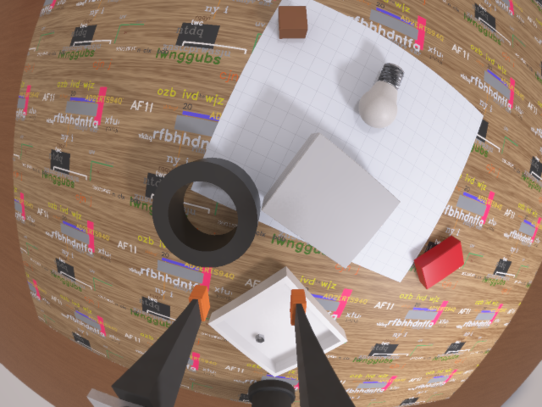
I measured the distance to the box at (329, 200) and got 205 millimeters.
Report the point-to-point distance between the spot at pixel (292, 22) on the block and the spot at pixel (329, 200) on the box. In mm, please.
It comes to 165 millimeters.
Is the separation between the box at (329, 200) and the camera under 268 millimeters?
yes
